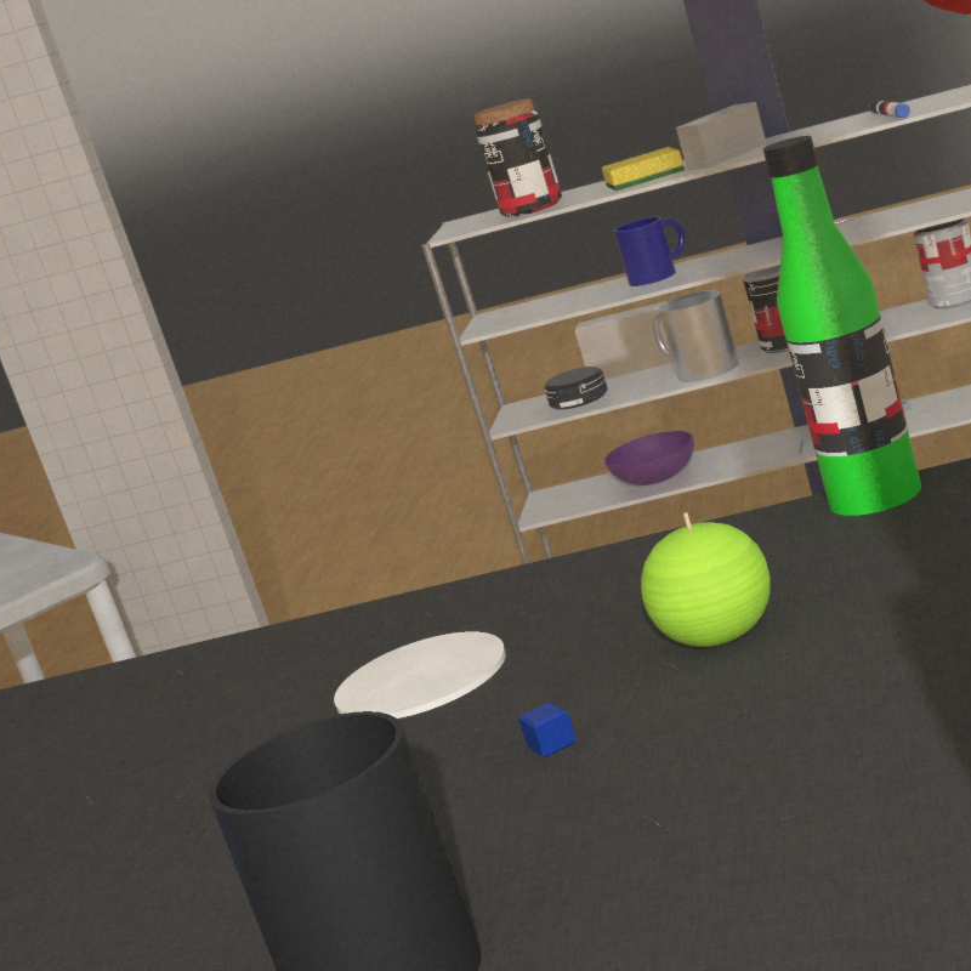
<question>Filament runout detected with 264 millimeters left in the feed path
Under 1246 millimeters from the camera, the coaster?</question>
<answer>yes</answer>
